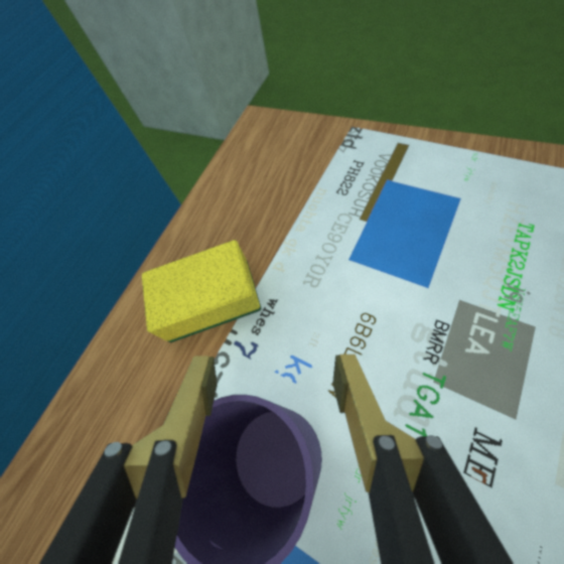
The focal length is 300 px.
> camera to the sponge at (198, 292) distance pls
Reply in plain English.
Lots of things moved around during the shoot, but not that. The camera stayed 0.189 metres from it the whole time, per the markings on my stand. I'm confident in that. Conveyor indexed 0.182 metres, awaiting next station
The camera is 0.189 metres from the sponge at (198, 292).
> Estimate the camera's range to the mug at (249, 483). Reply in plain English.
0.162 metres from the camera.
